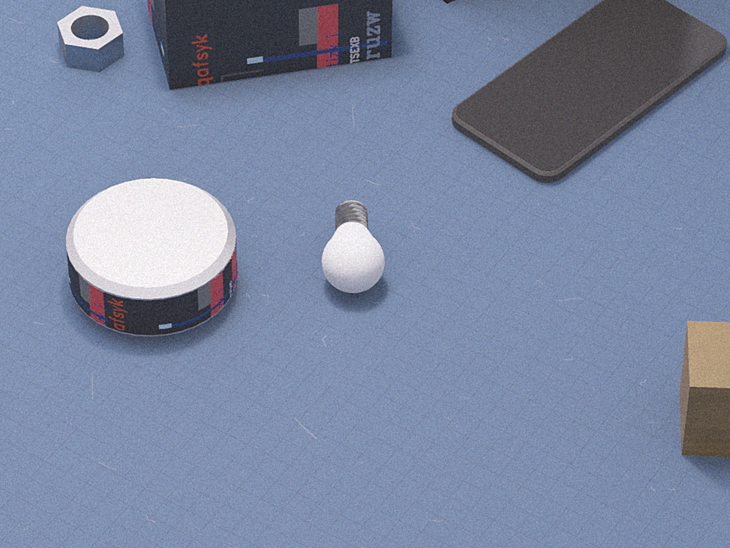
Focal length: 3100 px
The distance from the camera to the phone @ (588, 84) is 1.66 m.
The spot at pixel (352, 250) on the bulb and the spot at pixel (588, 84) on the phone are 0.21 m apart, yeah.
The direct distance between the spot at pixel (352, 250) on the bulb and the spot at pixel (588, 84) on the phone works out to 0.21 m.
